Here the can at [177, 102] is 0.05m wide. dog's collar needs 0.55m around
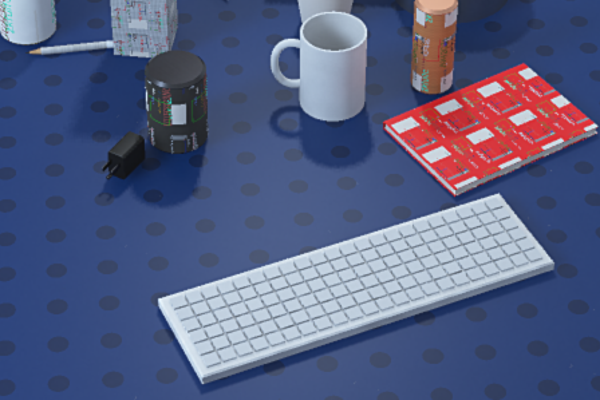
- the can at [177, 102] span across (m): 0.05
